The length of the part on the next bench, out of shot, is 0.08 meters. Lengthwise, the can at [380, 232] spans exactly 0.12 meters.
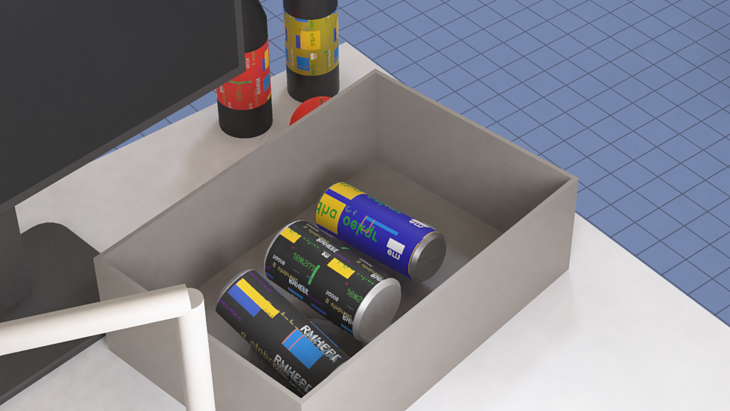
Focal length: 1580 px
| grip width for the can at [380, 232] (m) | 0.05 |
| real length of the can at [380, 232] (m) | 0.12 |
